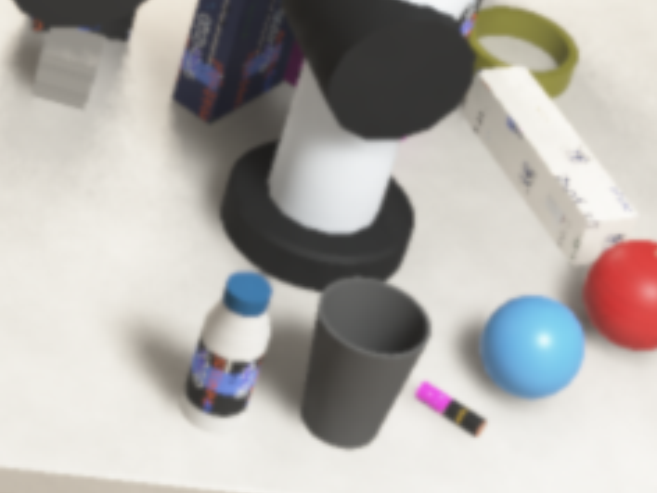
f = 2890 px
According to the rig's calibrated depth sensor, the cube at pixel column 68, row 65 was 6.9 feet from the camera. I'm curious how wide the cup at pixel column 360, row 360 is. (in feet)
For the cup at pixel column 360, row 360, the width is 0.2 feet.

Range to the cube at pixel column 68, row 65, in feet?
Measured from the camera, the cube at pixel column 68, row 65 is 6.9 feet away.

